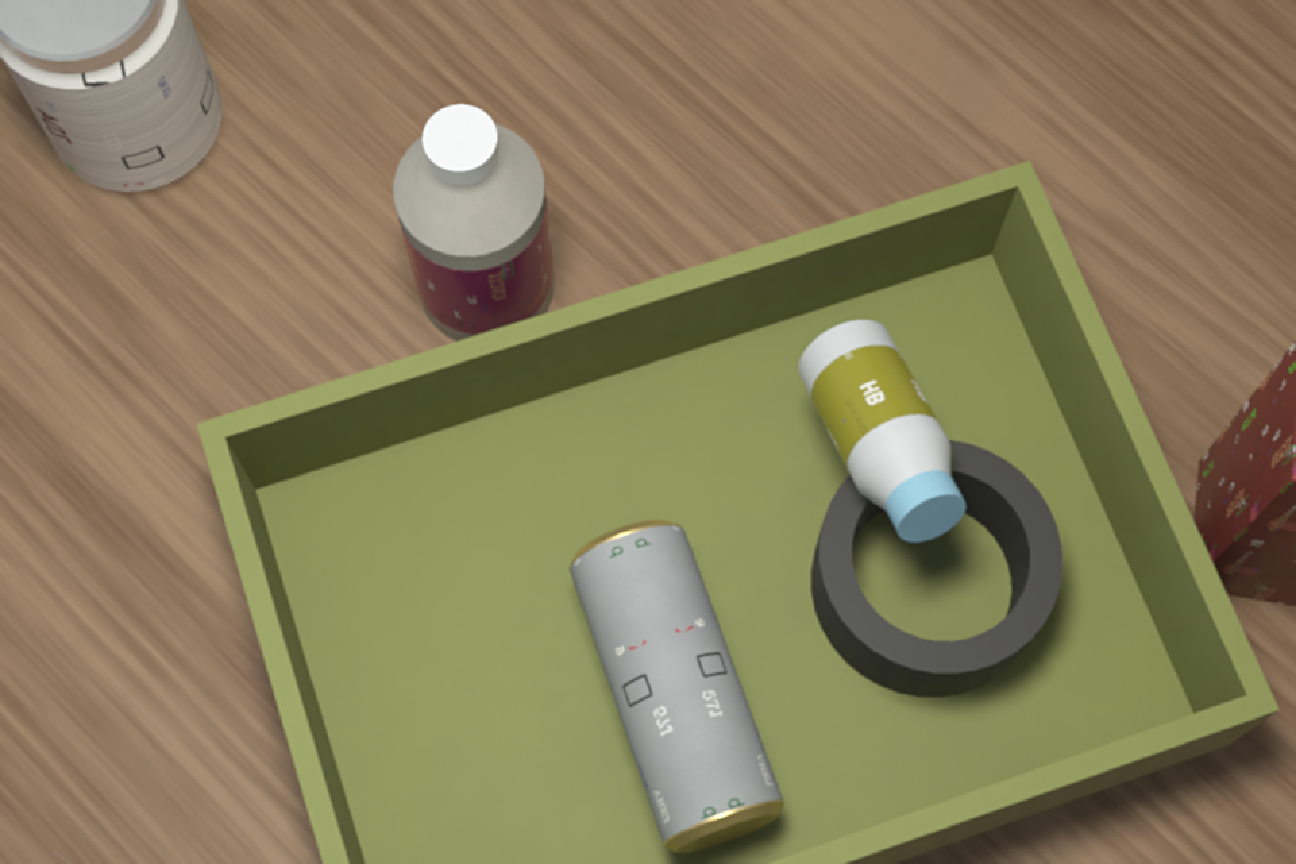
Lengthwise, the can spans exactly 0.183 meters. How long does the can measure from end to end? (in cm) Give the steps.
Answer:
True size = 18.3 cm (given)
So the length is 18.3 cm.
